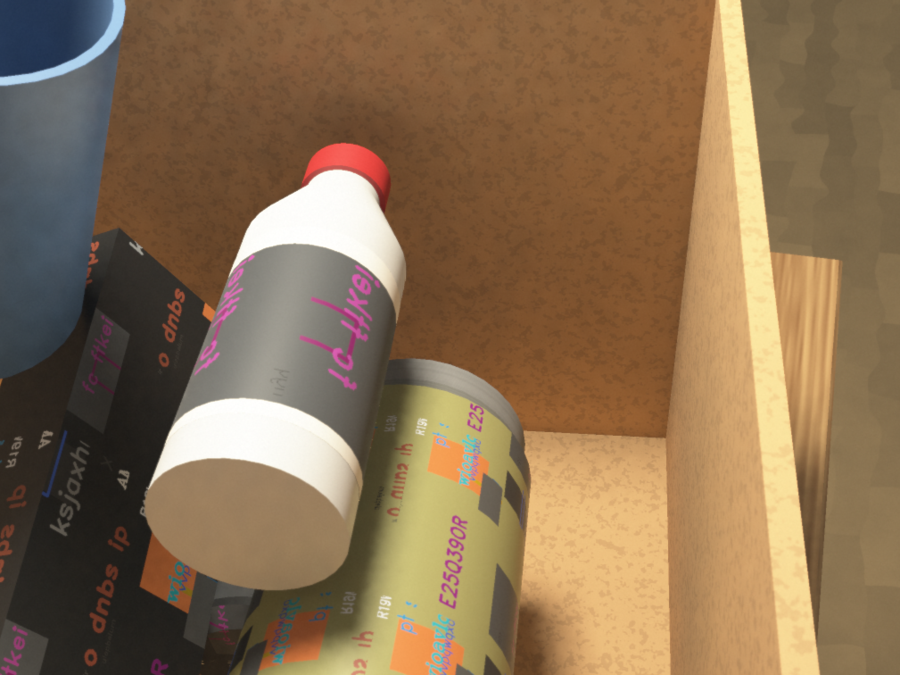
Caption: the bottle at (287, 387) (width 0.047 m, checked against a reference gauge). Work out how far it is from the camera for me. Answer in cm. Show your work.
Actual span ≈ 4.7 cm (your figure)
Opposite edges: (208, 333), (380, 396)
Span in pixels = √((380 − 208)² + (396 − 333)²) = 183 px
Focal length ≈ 1180 px
Depth = focal length × actual span / span in pixels = 1180 × 4.7 / 183 = 30.3 cm
